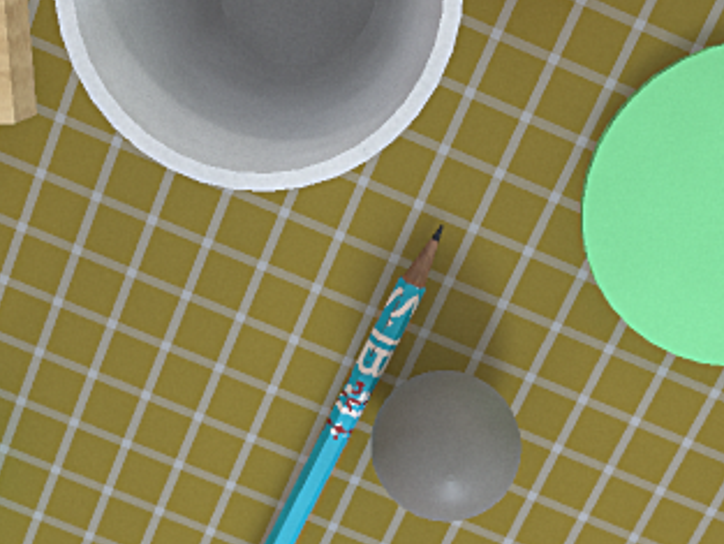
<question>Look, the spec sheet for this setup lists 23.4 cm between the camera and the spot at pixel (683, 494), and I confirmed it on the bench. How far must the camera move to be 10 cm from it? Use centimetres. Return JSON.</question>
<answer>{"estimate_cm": 13.4}</answer>
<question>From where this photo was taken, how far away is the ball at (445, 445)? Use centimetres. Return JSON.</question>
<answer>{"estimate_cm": 20.2}</answer>
